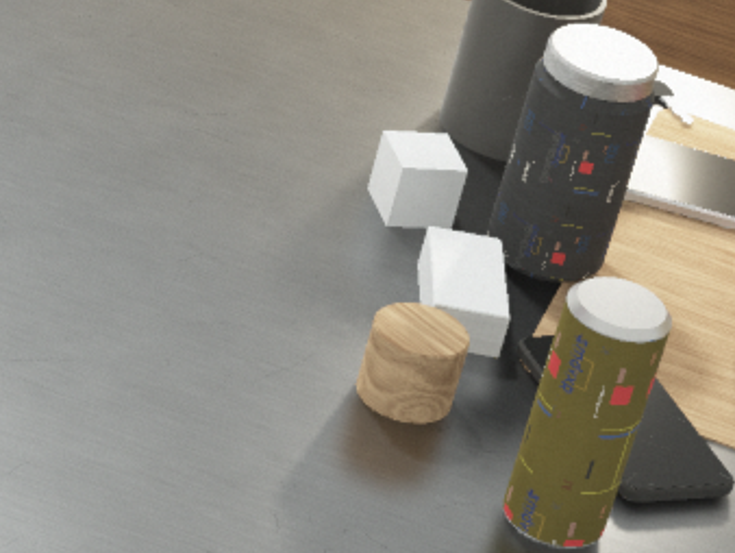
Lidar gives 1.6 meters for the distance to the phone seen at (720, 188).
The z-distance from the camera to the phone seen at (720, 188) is 1.6 meters.
